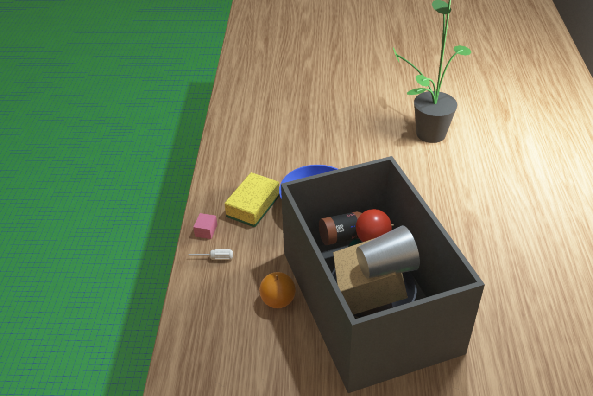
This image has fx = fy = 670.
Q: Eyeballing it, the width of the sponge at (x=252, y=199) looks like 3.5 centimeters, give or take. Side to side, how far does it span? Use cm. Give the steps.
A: Depth ≈ 127.7 cm
Edges: (237, 187), (267, 211)
Apparent size = √((267 - 237)² + (211 - 187)²) = 38 px
Physical size = depth · apparent size / focal length = 127.7 · 38 / 670 = 7.2 cm
